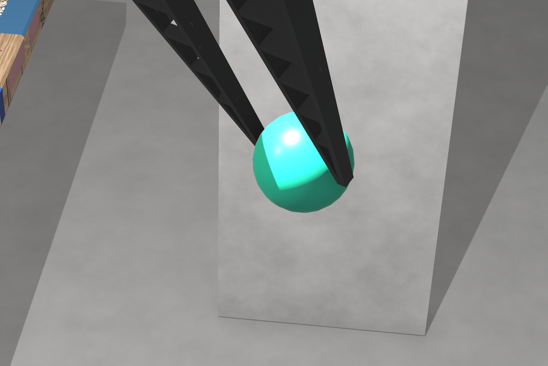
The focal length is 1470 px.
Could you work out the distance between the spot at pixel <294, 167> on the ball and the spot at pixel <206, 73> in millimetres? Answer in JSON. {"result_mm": 49}
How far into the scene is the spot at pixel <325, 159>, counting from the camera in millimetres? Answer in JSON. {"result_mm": 549}
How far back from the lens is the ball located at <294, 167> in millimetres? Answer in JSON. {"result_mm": 556}
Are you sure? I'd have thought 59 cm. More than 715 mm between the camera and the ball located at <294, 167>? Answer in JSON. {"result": false}
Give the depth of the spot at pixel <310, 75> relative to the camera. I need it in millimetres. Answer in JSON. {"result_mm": 492}
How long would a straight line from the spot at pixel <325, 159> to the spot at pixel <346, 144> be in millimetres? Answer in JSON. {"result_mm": 22}
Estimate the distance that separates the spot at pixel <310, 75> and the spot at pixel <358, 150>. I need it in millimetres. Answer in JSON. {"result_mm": 1122}
